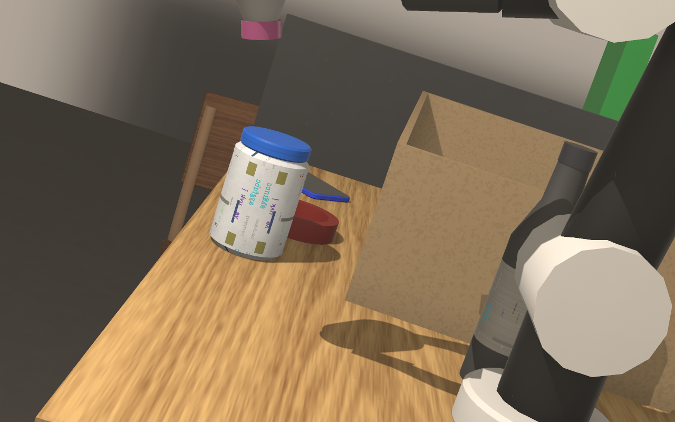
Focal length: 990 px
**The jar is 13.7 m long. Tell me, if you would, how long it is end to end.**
About 13.7cm, going by the photo. Is 13.7 m a typo?

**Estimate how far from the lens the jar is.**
100.9cm

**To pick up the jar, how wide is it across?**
7.9cm

